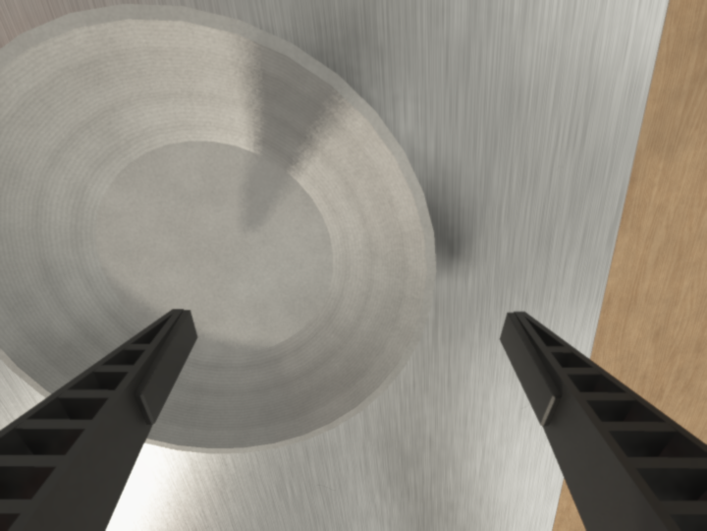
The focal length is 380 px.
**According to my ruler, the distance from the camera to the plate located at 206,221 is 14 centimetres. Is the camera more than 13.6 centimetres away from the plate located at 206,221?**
yes

